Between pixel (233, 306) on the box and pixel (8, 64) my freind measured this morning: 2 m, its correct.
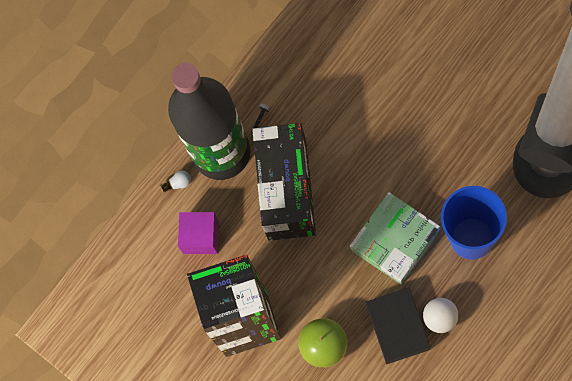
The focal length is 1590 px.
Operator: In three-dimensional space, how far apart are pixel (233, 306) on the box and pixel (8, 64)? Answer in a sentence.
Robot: The direct distance between pixel (233, 306) on the box and pixel (8, 64) works out to 2 m.
